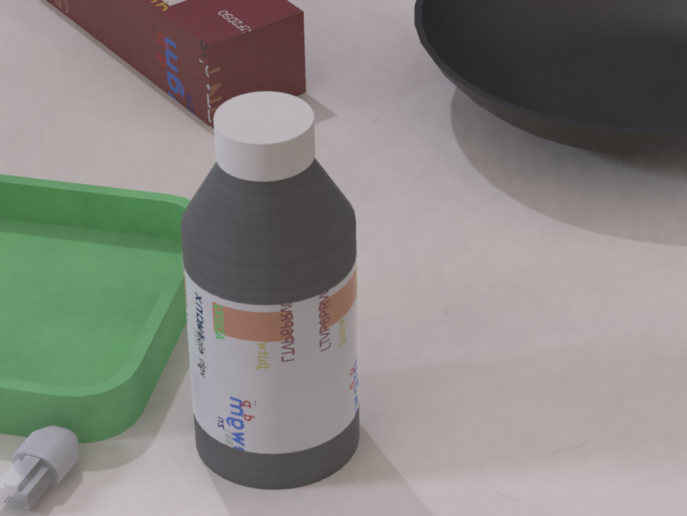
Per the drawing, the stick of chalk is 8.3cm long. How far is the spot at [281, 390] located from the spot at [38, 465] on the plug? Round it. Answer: I get 8cm.
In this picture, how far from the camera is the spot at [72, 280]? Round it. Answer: Close to 83cm.
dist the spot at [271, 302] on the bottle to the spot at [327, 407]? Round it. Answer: About 5cm.
